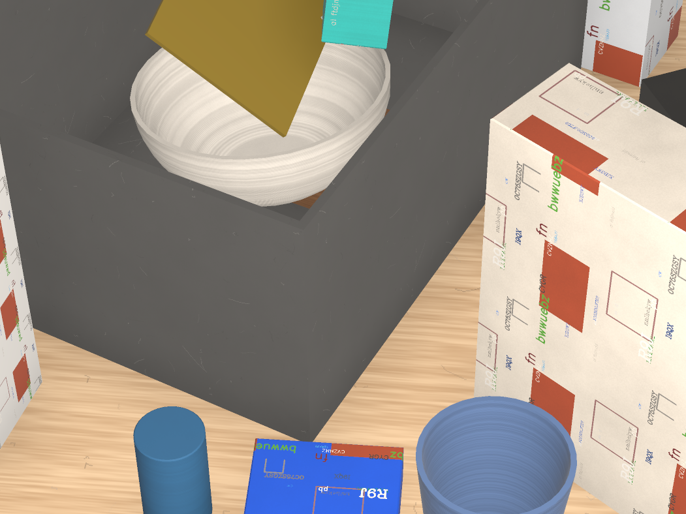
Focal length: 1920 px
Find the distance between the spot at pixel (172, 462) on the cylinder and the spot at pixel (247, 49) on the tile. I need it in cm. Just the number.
27.4
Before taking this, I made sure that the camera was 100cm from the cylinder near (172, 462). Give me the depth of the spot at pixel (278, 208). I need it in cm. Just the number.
122.7
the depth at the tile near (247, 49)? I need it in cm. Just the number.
114.3
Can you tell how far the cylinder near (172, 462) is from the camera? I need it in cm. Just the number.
100
